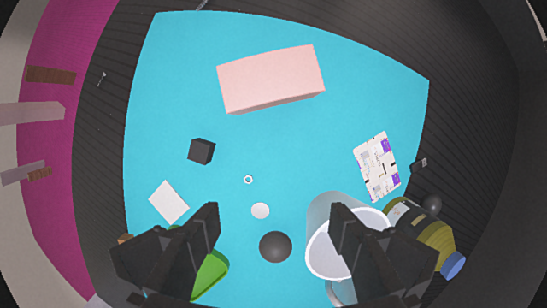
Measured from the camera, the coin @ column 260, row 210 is 8.9in away.
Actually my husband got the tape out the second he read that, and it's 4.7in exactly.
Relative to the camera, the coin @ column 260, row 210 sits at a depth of 4.7in.
